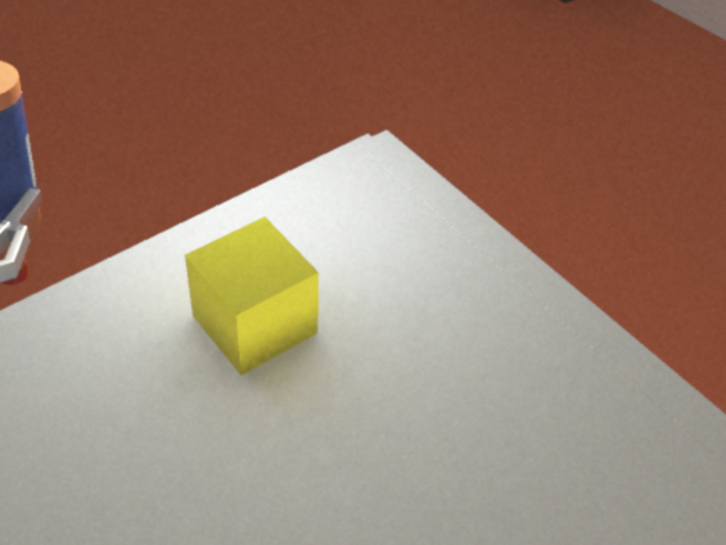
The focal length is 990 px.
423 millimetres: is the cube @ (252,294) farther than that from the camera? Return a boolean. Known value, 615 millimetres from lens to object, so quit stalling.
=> true
